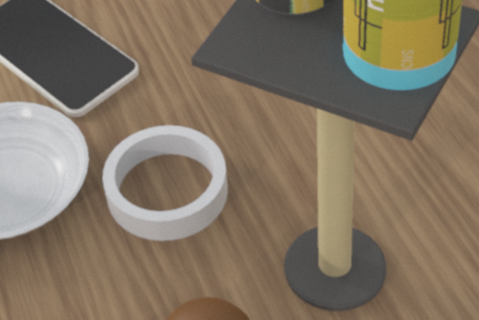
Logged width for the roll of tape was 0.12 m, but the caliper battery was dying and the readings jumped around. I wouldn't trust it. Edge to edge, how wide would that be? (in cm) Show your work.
Distance from the camera ≈ 86.3 cm
Edges: (105, 195), (225, 171)
Size in pixels = √((225 − 105)² + (195 − 171)²) = 122 px
Focal length ≈ 1140 px
Real size = distance from the camera × size in pixels ÷ focal length = 86.3 × 122 ÷ 1140 = 9.2 cm
